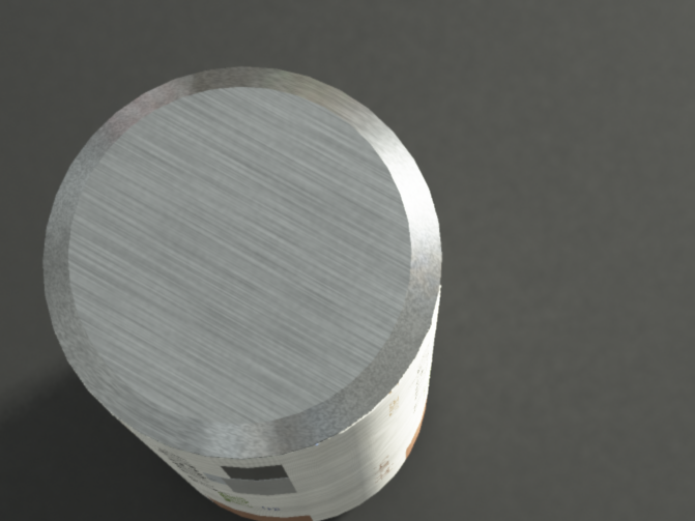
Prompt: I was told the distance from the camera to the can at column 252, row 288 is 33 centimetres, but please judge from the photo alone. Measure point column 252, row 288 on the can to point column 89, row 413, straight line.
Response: roughly 14 centimetres

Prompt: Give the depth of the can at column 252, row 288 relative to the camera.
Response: roughly 26.1 centimetres

